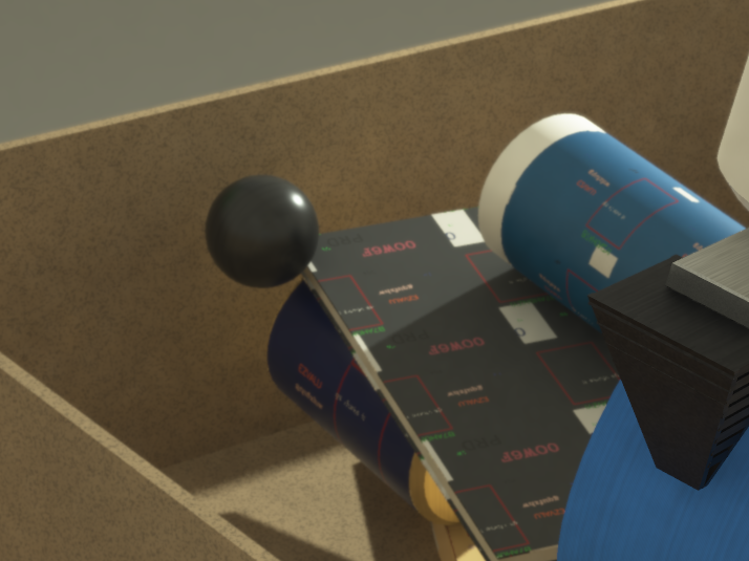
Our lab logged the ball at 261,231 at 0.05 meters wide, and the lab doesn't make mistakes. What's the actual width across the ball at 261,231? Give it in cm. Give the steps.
True span = 5.0 cm, as given
There's nothing to calculate: the width is 5.0 cm.
